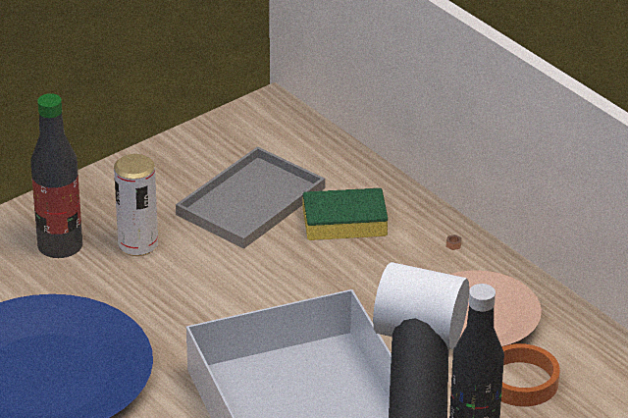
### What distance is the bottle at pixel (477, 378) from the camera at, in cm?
290 centimetres.

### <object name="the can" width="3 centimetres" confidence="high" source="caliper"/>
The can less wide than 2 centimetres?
No.

